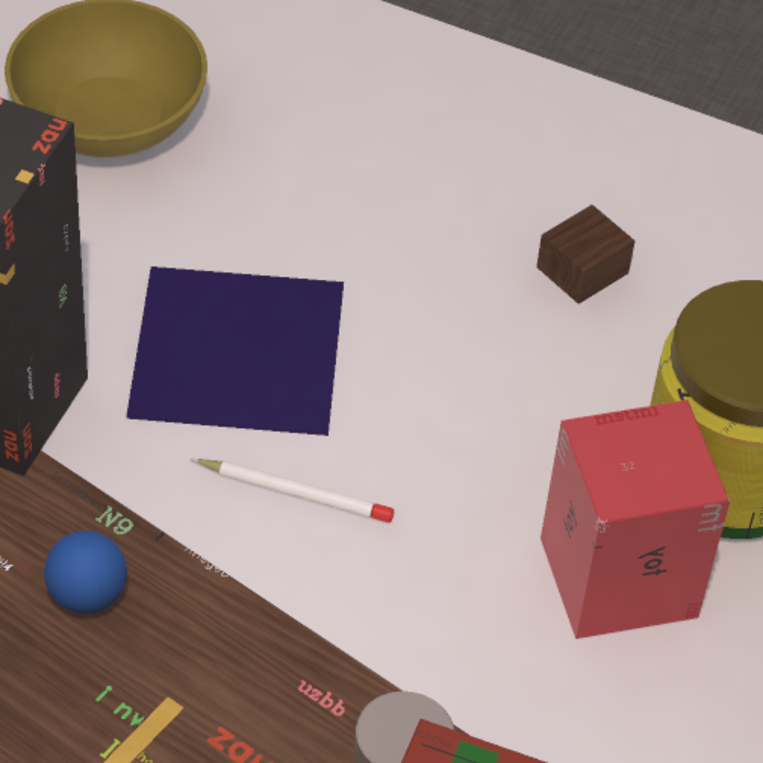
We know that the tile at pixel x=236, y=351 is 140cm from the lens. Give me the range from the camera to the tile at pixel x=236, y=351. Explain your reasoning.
Depth ≈ 140.0 cm (your figure)
So the depth is 140.0 cm.
